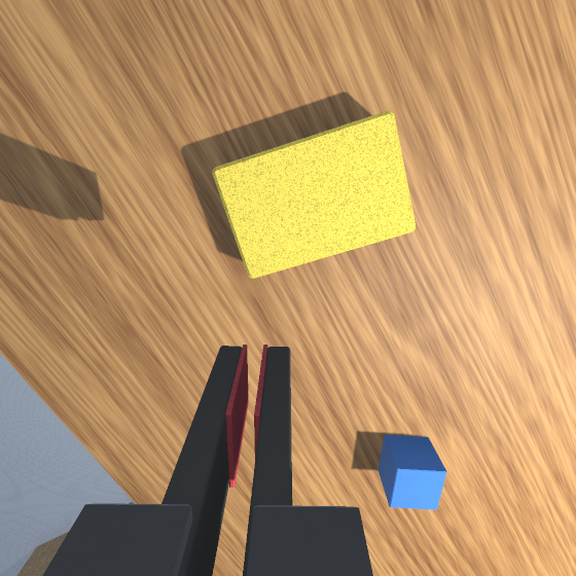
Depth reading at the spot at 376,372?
27 centimeters
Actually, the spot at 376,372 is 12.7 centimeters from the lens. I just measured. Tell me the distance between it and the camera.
12.7 centimeters
